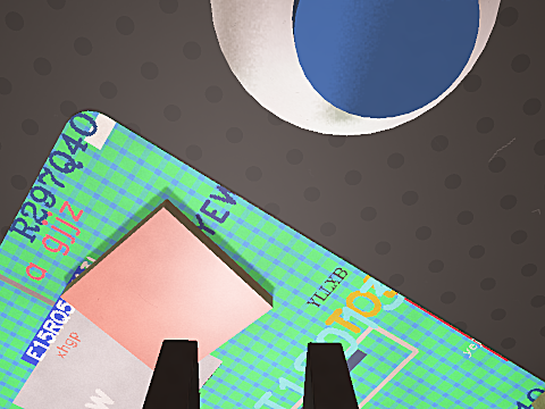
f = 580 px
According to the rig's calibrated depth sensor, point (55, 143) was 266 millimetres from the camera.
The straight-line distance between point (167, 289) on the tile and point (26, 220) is 76 millimetres.
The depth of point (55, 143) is 266 millimetres.
